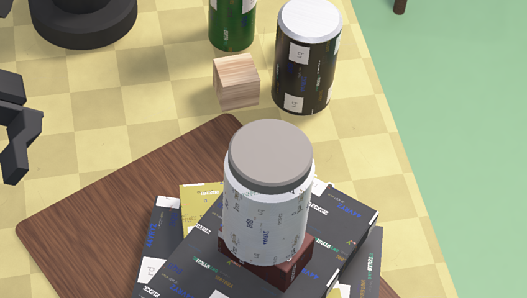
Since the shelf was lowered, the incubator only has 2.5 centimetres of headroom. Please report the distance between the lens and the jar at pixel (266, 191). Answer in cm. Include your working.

Actual size ≈ 7.0 cm
Edge pixels: (223, 190), (310, 193)
Size in the image = √((310 - 223)² + (193 - 190)²) = 87 px
Focal length ≈ 970 px
Depth = focal length × actual size / size in the image = 970 × 7.0 / 87 = 78.0 cm
